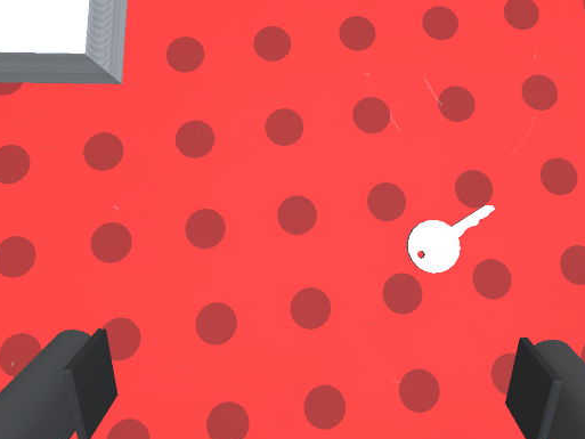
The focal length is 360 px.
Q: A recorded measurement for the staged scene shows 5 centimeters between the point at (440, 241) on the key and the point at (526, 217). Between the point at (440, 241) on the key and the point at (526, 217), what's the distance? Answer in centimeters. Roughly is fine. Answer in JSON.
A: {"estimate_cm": 5}
